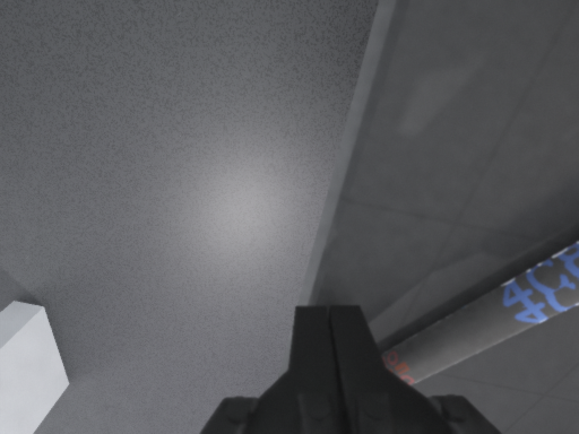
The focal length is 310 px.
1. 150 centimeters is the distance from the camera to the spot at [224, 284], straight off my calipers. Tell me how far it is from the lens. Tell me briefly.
It's 150 centimeters away.
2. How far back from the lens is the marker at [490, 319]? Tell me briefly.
10.1 centimeters from the camera.
